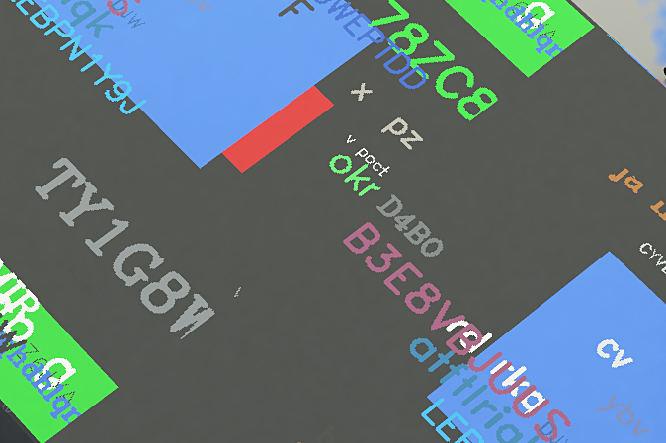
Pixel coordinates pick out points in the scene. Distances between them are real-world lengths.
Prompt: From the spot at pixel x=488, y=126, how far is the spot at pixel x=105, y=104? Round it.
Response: 3 inches.

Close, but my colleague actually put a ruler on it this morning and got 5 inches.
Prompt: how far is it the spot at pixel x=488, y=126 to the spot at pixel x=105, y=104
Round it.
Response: 5 inches.

